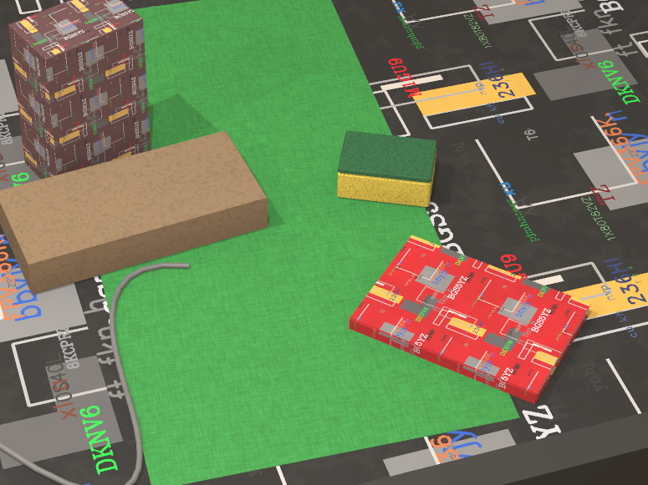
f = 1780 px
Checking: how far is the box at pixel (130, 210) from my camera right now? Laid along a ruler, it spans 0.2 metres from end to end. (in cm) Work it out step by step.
Actual span = 20.0 cm, as given
Edge pixels: (9, 244), (253, 174)
Apparent span = √((253 − 9)² + (244 − 174)²) = 254 px
Depth = focal length × actual span / apparent span = 1780 × 20.0 / 254 = 140.2 cm
